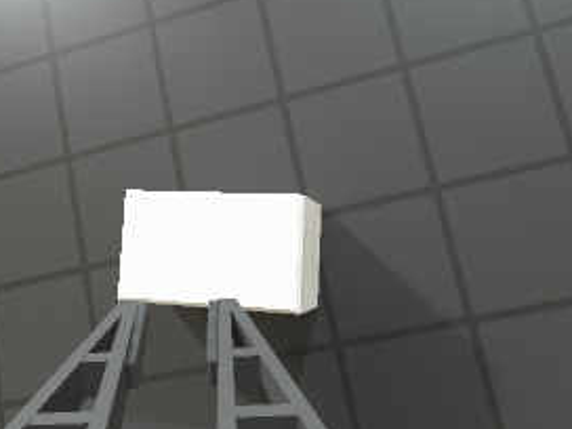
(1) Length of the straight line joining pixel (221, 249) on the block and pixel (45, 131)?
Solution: 9 cm
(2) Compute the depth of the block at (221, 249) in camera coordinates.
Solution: 16.8 cm
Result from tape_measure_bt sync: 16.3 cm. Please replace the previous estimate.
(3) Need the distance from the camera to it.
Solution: 16.3 cm
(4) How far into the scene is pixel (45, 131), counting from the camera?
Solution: 21 cm
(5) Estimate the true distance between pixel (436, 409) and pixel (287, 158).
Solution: 8 cm
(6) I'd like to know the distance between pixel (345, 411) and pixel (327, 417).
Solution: 0.6 cm
